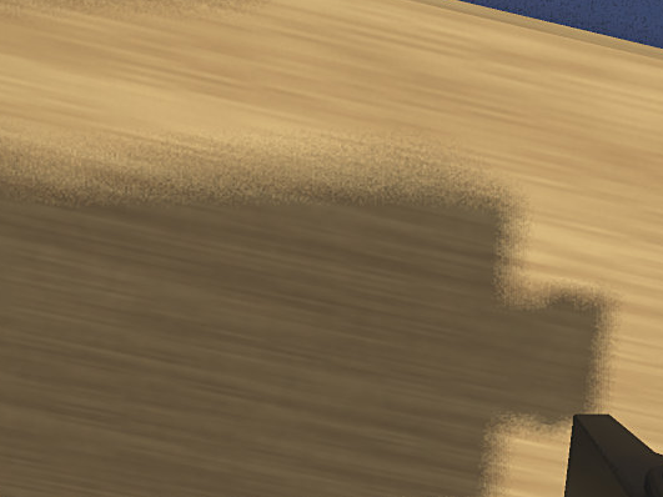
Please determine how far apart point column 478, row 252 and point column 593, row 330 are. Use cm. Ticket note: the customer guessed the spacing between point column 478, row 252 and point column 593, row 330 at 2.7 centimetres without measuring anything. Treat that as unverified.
2.8 cm
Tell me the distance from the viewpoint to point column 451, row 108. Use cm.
13.5 cm
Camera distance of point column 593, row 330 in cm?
14.8 cm
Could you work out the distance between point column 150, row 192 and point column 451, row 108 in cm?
5.6 cm
